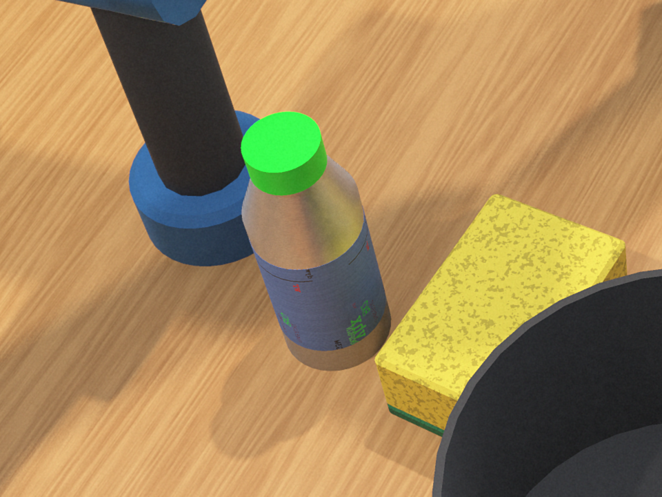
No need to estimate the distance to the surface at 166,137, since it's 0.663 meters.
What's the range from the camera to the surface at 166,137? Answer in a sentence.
I'll go with the given 0.663 meters.
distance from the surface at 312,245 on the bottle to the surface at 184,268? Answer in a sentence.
It comes to 0.128 meters.
